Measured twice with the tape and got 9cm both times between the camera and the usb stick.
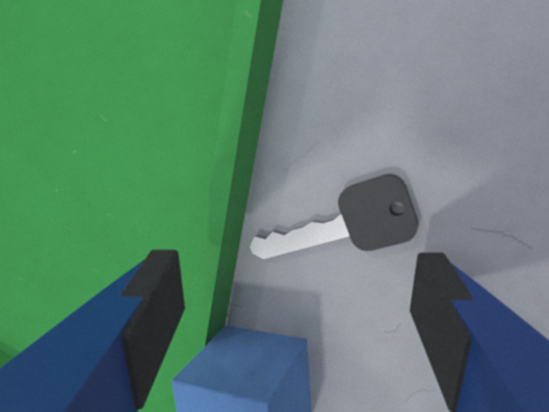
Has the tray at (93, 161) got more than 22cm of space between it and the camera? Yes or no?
No.
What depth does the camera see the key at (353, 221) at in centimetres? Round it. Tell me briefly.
Approximately 11cm.
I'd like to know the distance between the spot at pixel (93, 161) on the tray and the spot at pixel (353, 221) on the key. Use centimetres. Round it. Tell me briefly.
Close to 9cm.
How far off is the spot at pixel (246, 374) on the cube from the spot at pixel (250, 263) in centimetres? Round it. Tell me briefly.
It comes to 3cm.
